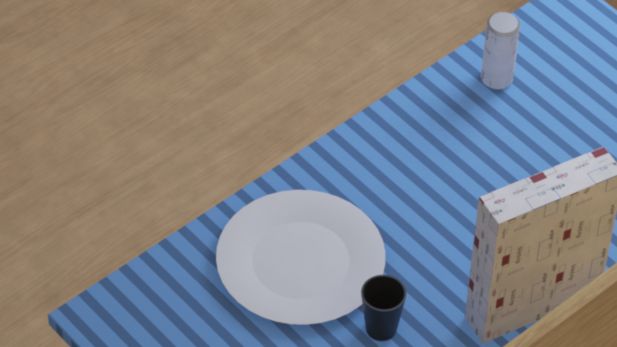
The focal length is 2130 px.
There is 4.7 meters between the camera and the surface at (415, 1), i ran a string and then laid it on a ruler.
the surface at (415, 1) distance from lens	4.7 meters
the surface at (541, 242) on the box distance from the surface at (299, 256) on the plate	0.4 meters
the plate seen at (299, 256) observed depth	3.3 meters
